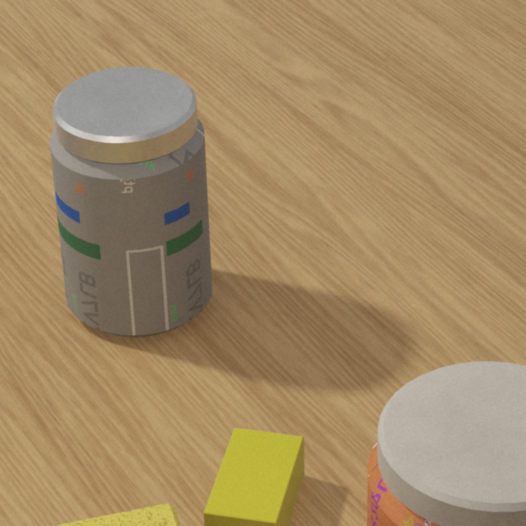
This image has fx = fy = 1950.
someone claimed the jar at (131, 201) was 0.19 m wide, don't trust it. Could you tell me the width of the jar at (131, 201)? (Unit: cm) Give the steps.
Distance ≈ 92.6 cm
Edge pixels: (56, 206), (207, 198)
Apparent span = sqrt((207 - 56)^2 + (206 - 198)^2) = 151 px
Actual span = distance * apparent span / focal length = 92.6 * 151 / 1950 = 7.2 cm
